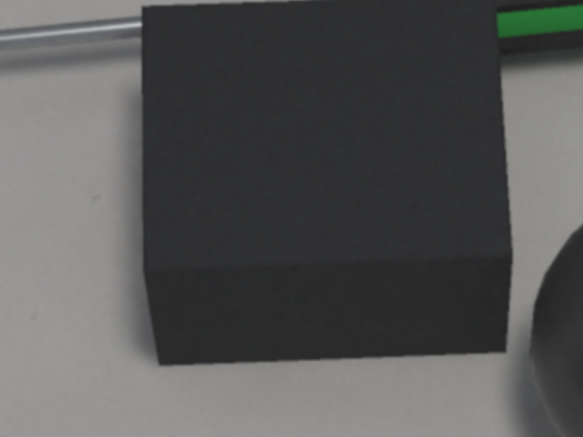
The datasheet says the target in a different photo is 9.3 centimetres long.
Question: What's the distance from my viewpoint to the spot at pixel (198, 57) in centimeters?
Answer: 42.2

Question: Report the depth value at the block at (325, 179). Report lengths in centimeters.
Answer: 41.3

